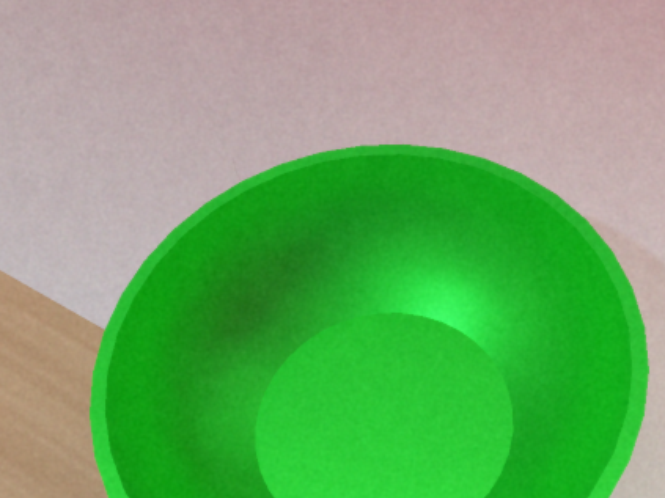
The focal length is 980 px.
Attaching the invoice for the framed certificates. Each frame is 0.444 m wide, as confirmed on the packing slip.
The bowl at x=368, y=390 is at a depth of 0.215 m.
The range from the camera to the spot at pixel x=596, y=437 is 0.182 m.
